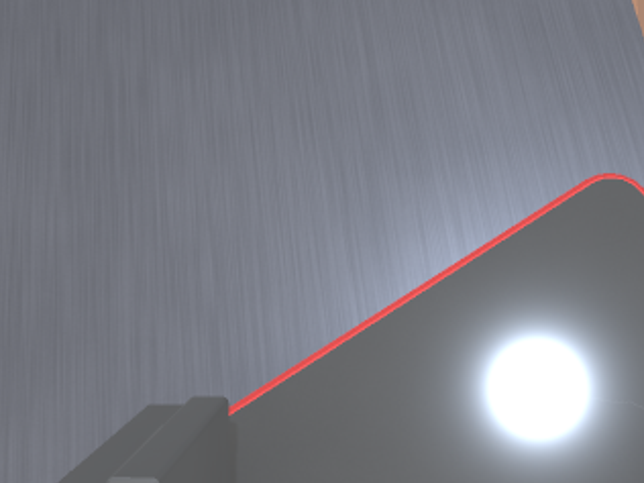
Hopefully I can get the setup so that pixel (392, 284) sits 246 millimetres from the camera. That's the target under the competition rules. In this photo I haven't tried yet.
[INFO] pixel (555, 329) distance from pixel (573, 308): 6 millimetres
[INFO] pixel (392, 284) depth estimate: 177 millimetres
